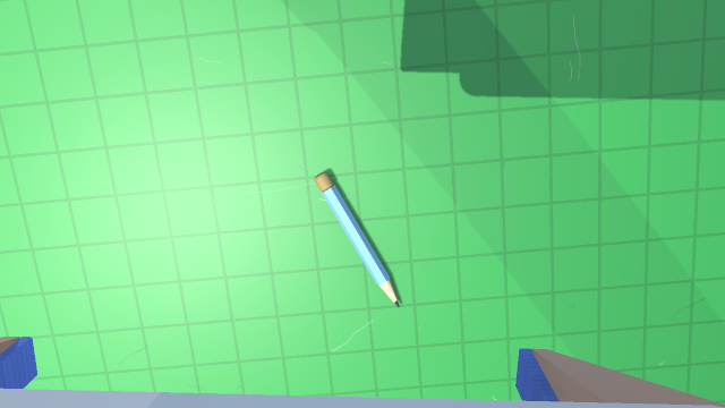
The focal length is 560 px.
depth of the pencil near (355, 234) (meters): 0.31
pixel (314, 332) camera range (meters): 0.33
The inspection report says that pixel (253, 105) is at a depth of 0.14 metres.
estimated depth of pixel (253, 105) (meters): 0.14
